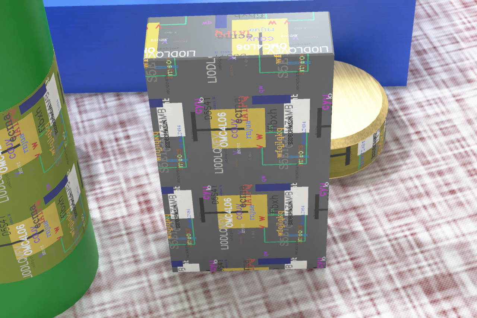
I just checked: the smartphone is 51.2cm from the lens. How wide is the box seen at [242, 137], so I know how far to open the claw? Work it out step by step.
Distance: about 49.0 cm
Endpoints: (155, 145), (330, 139)
Apparent size = sqrt((330 - 155)^2 + (145 - 139)^2) = 175 px
Focal length: about 970 px
Actual size = distance * apparent size / focal length = 49.0 * 175 / 970 = 8.8 cm
